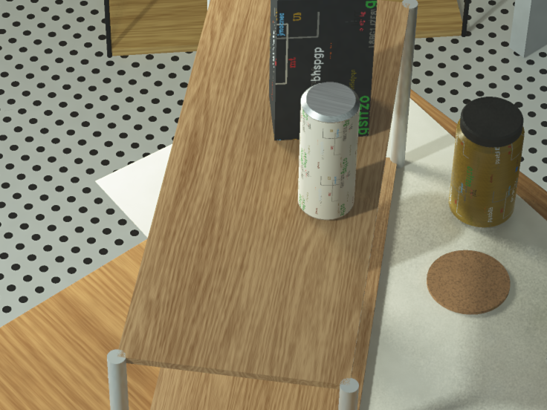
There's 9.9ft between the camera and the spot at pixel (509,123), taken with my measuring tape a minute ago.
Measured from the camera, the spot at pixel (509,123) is 9.9ft away.
